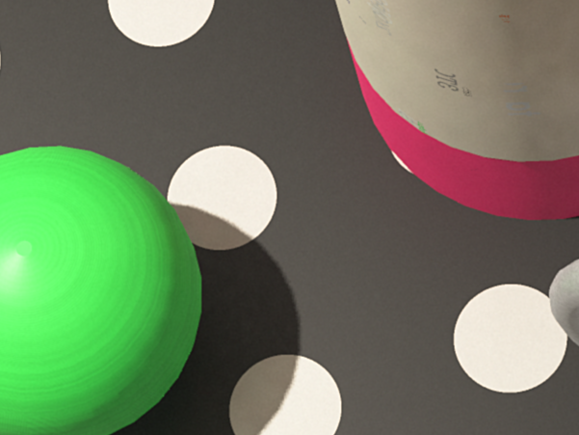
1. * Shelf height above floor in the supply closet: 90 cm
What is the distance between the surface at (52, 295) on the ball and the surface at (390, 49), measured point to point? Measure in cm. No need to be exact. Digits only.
9
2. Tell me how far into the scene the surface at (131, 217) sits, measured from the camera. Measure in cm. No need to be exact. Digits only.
77
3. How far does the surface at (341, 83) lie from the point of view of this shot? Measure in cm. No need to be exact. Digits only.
84
